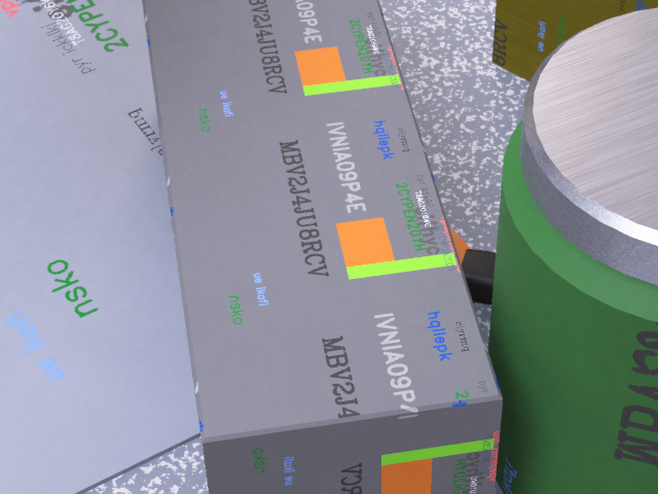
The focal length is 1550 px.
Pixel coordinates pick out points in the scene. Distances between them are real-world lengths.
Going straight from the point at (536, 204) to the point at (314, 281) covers 6 centimeters.
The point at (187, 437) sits 42.2 centimeters from the camera.
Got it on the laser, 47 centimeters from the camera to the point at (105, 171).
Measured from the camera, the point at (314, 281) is 34.7 centimeters away.
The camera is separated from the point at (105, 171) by 47 centimeters.
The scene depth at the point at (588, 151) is 30.9 centimeters.
